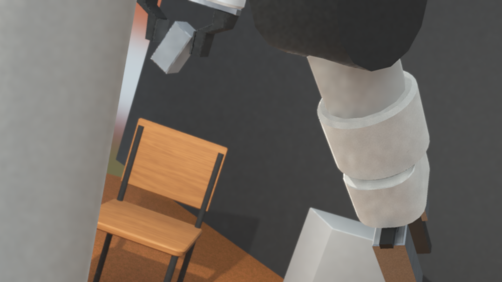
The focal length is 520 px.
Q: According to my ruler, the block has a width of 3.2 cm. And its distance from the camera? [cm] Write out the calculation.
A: Actual span = 3.2 cm (given)
Edges: (163, 39), (189, 56)
Span in the image = sqrt((189 - 163)**2 + (56 - 39)**2) = 31 px
Distance = focal length * actual span / span in the image = 520 * 3.2 / 31 = 53.7 cm
